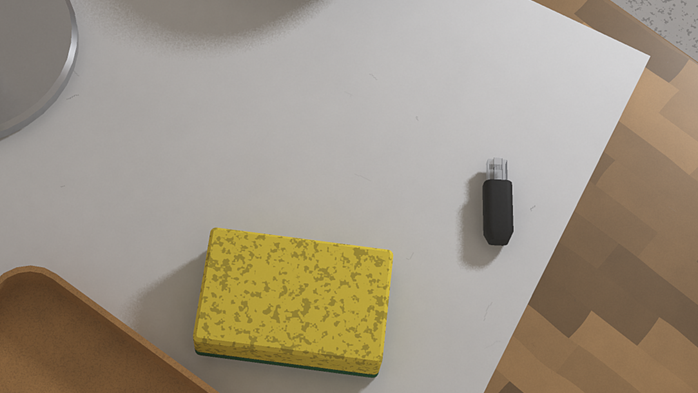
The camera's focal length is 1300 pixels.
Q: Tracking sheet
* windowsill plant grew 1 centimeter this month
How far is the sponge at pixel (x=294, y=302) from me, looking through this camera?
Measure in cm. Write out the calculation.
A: Real size ≈ 10.4 cm
Edges: (200, 290), (386, 314)
Size in pixels = √((386 - 200)² + (314 - 290)²) = 188 px
Distance = focal length · real size / size in pixels = 1300 · 10.4 / 188 = 71.9 cm
